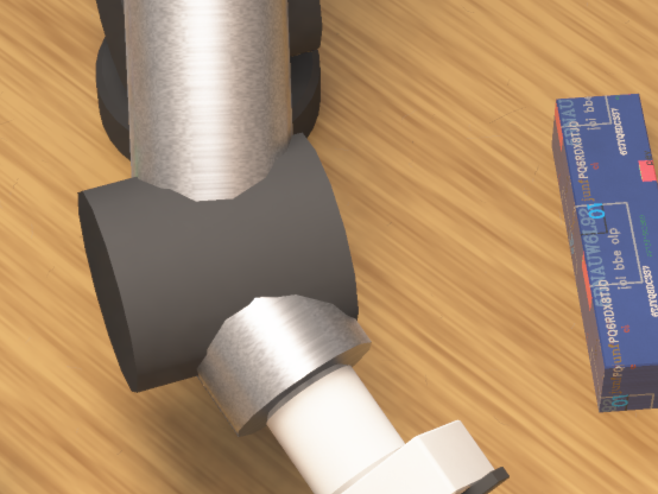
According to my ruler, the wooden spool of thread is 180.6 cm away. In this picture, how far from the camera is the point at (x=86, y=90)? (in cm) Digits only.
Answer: 149.3
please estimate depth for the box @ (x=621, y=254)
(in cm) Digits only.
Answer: 137
